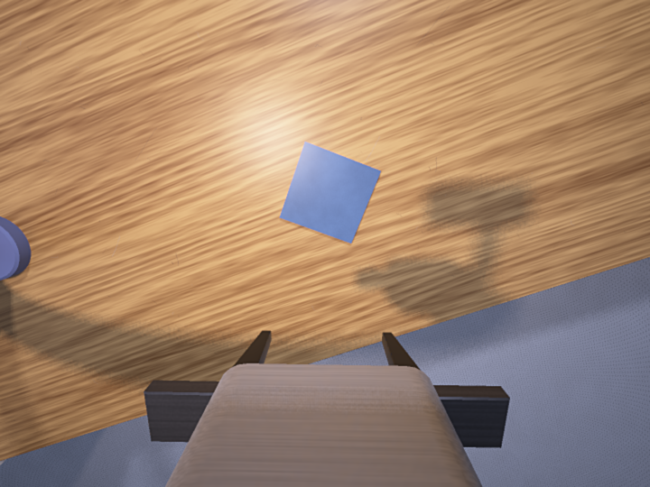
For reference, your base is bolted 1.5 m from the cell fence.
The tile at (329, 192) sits 0.399 m from the camera.
